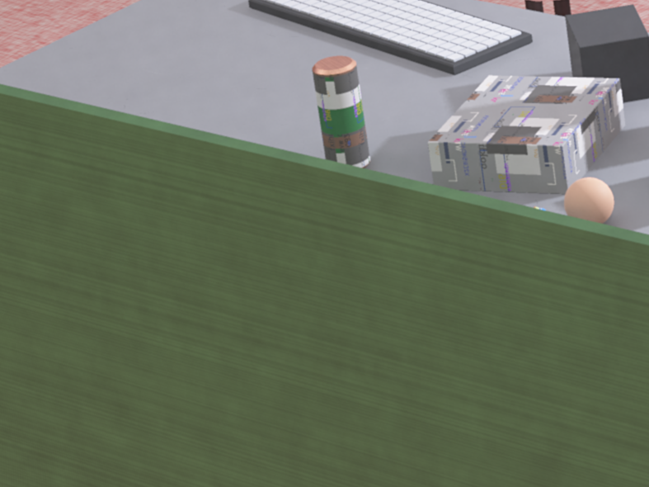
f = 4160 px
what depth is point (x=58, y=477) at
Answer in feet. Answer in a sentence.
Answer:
It's roughly 15.9 ft from the lens.
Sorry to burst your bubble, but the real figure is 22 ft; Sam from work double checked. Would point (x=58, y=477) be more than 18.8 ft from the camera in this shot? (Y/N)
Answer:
Y
